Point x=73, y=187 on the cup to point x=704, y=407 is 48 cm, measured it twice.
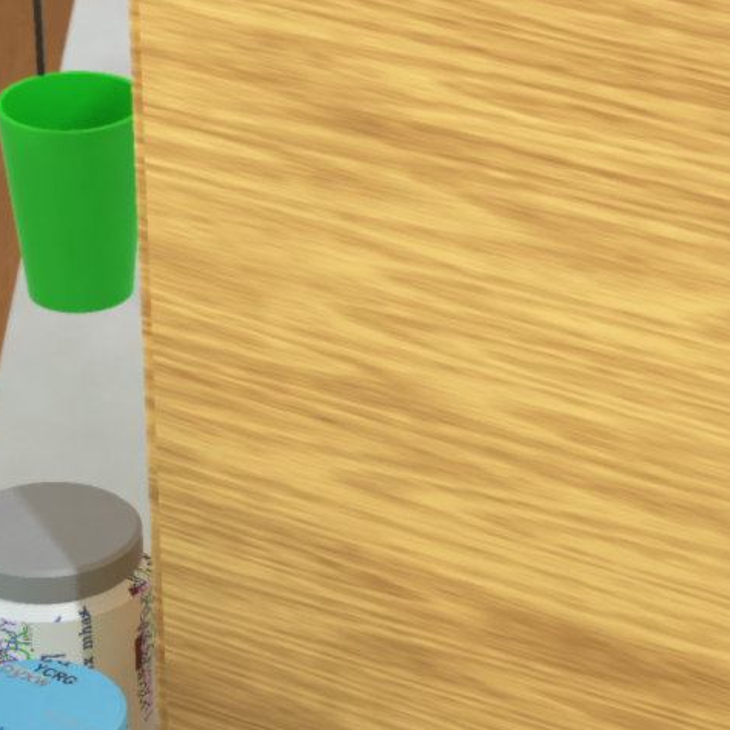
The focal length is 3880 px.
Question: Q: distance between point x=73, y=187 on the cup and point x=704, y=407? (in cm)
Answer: 48cm

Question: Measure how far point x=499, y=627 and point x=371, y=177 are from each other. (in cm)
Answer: 14cm

